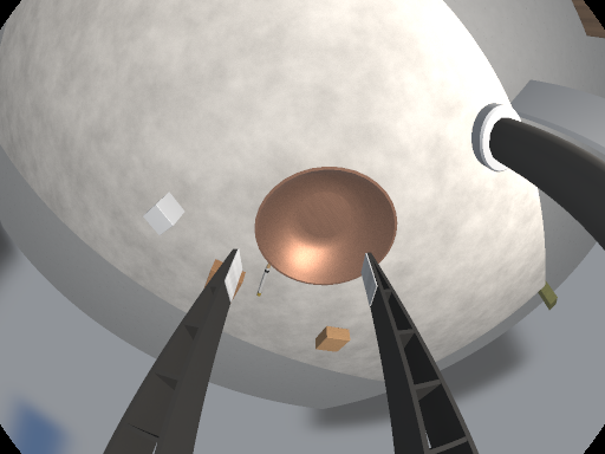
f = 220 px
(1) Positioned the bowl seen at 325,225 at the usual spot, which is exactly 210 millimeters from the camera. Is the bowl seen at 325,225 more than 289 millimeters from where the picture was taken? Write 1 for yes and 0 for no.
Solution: 0
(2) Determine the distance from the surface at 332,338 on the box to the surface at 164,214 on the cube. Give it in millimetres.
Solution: 272
